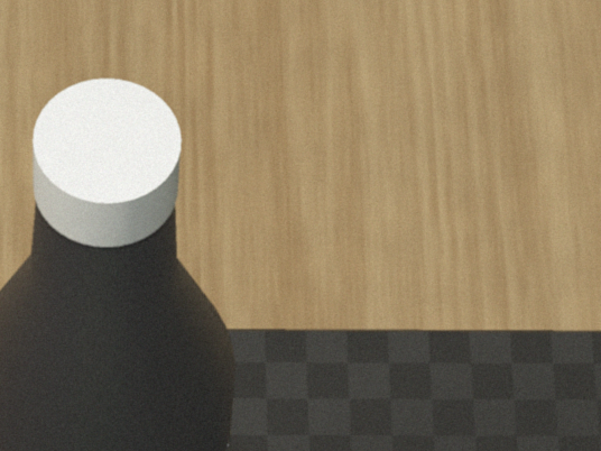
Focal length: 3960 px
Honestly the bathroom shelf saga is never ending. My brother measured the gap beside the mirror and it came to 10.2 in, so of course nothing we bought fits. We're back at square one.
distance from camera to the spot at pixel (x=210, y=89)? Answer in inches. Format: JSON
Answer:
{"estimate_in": 84.8}
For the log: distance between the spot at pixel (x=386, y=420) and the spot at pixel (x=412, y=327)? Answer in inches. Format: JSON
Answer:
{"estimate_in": 41.1}
